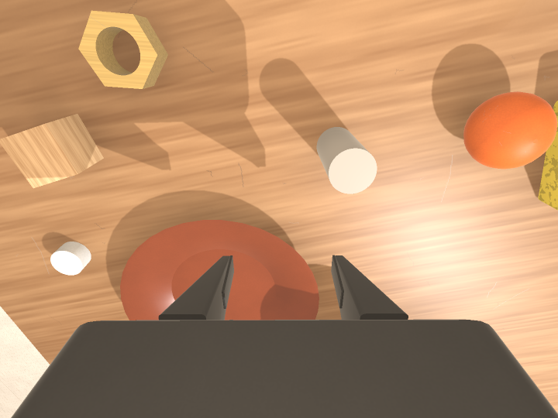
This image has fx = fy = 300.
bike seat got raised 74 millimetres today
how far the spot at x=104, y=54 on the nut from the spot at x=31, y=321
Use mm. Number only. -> 226
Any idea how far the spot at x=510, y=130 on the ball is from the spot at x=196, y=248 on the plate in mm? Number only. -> 191
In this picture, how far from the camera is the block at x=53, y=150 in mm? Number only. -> 156
